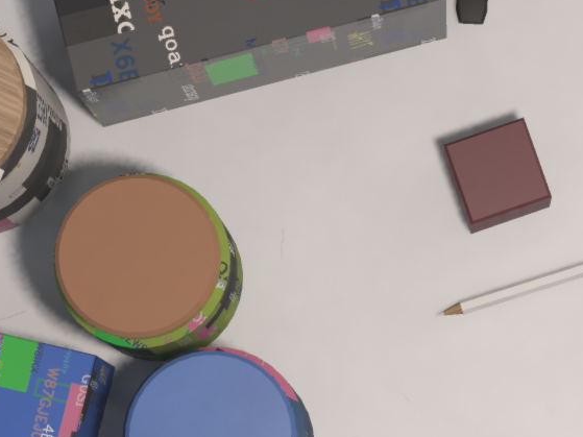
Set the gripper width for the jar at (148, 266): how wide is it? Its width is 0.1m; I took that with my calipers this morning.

0.1m

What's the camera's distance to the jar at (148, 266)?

~1.65m

